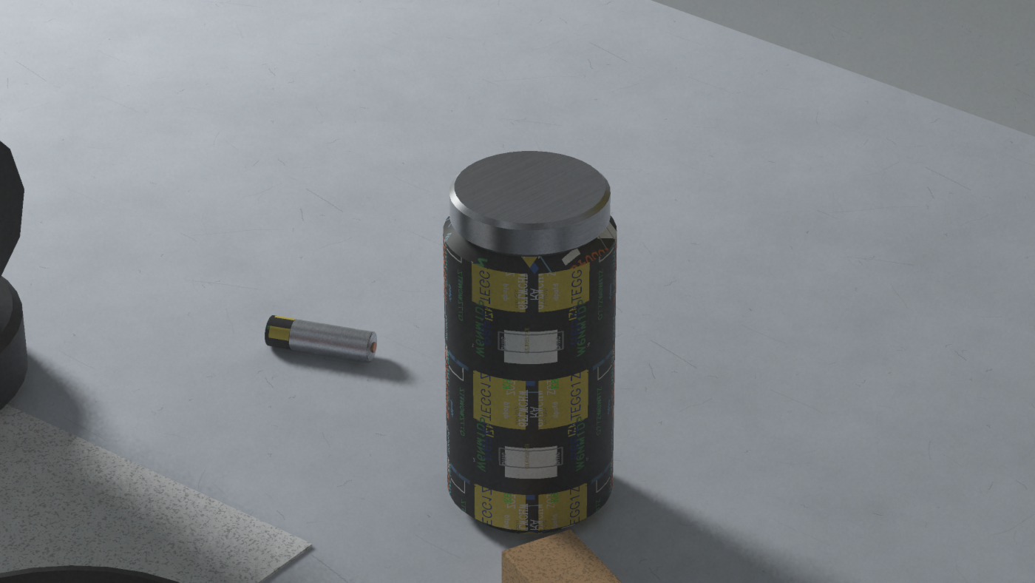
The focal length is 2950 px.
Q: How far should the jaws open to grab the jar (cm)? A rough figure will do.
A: Roughly 7cm.
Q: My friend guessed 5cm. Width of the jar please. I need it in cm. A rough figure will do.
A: Roughly 7cm.
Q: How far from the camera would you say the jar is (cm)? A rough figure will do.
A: Roughly 117cm.
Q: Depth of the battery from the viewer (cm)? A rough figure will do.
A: Roughly 134cm.
